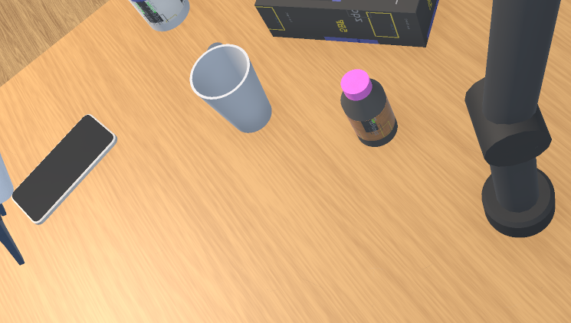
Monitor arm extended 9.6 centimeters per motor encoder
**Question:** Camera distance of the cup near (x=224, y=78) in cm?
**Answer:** It's 83.7 cm away.

